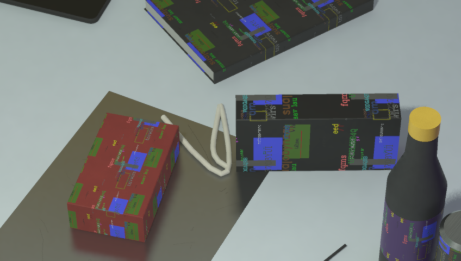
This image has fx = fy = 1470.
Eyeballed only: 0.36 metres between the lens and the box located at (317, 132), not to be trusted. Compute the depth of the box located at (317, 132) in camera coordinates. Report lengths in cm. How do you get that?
Physical span ≈ 17.9 cm
Edges: (236, 133), (399, 131)
Span in pixels = √((399 − 236)² + (133 − 131)²) = 163 px
Distance = focal length × physical span / span in pixels = 1470 × 17.9 / 163 = 161.4 cm
